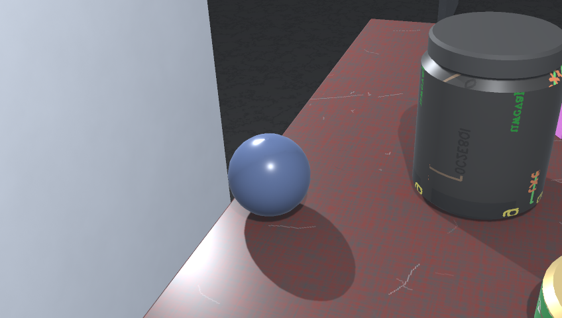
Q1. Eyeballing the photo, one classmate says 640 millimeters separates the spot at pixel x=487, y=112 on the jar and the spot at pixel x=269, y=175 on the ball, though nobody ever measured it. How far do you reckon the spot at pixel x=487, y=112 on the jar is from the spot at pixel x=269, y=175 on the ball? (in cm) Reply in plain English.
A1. A straight line from the spot at pixel x=487, y=112 on the jar to the spot at pixel x=269, y=175 on the ball would be 13.4 centimeters long.

